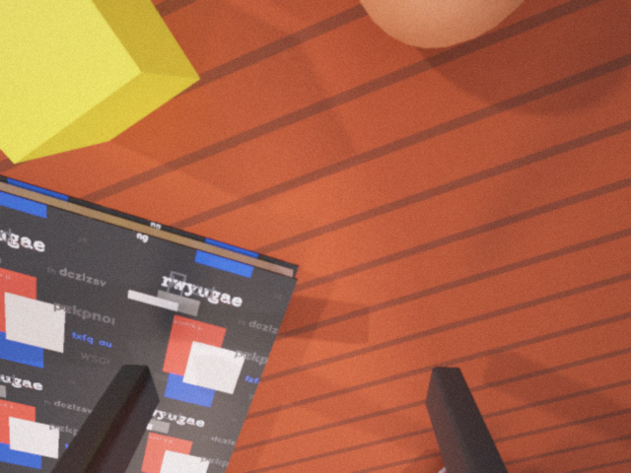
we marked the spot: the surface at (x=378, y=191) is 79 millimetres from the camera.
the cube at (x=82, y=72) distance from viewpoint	46 millimetres.
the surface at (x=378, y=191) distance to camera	79 millimetres.
